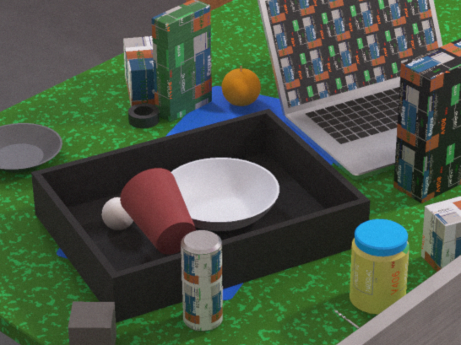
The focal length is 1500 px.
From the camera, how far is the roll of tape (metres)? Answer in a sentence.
Its depth is about 2.46 m.

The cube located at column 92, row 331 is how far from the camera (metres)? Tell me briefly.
1.94 m or so.

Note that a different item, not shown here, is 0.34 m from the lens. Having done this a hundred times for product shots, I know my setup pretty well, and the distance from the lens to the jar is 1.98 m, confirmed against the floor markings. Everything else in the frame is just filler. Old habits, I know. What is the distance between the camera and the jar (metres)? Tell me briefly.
1.98 m, as you mentioned.

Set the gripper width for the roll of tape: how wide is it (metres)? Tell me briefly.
0.05 m

